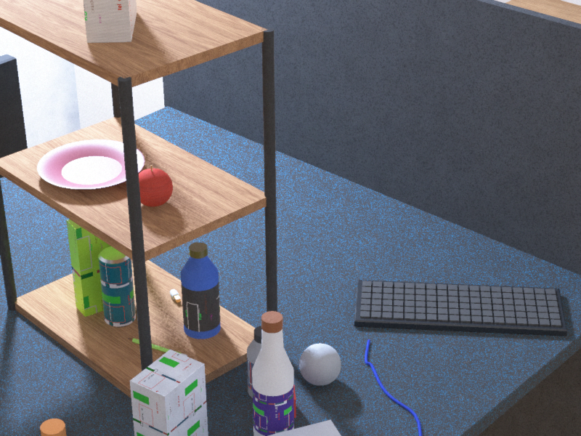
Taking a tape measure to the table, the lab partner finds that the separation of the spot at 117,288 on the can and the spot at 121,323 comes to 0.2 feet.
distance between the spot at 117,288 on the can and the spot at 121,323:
0.2 feet
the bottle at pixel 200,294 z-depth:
5.7 feet
